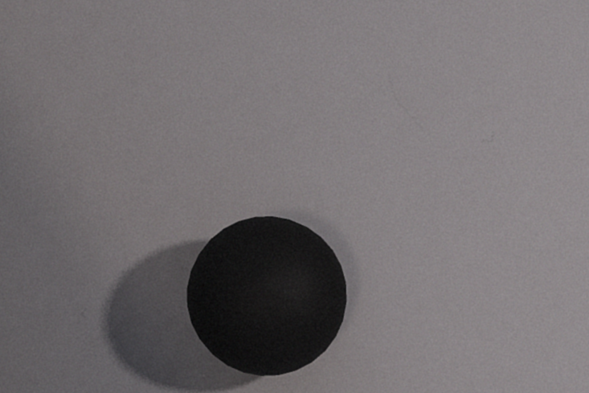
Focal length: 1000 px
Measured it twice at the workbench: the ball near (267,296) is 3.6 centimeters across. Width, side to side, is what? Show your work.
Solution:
Actual size ~ 3.6 cm (your figure)
No estimate is needed, so the answer is 3.6 cm.
